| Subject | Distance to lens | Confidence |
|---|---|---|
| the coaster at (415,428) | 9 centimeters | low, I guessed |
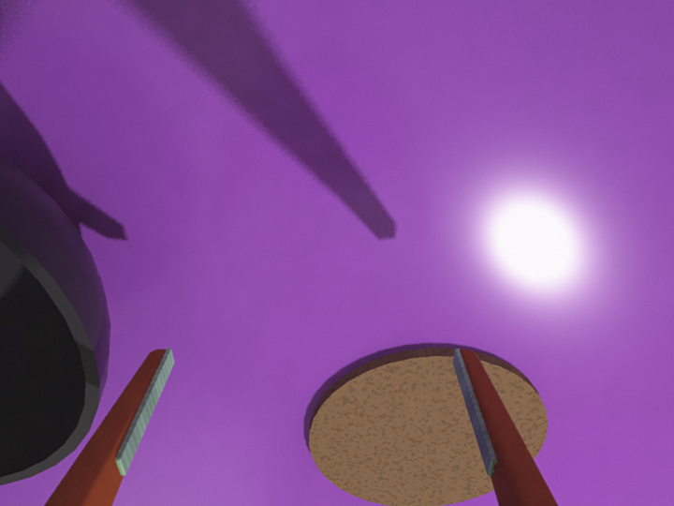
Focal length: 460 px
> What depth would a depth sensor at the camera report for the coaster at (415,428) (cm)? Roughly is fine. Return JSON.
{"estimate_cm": 17}
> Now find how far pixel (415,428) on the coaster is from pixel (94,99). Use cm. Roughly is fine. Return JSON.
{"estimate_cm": 15}
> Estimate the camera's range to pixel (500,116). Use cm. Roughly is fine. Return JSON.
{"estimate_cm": 11}
